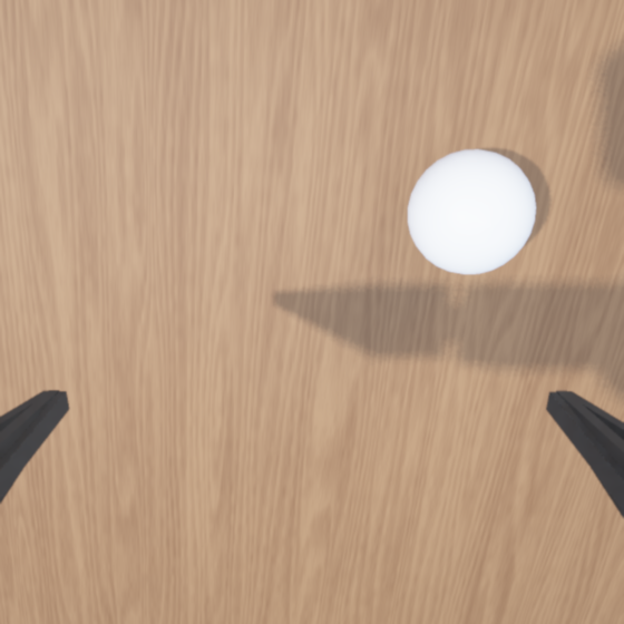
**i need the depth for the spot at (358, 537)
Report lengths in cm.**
Around 24.9 centimetres.

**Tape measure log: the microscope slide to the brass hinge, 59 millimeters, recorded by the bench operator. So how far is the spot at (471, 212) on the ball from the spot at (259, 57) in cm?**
Around 8.7 centimetres.

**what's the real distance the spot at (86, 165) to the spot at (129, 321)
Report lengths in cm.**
Around 6 centimetres.

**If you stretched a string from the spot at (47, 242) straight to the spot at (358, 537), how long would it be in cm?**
Around 18.3 centimetres.

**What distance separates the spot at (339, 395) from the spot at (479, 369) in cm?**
Around 5.8 centimetres.

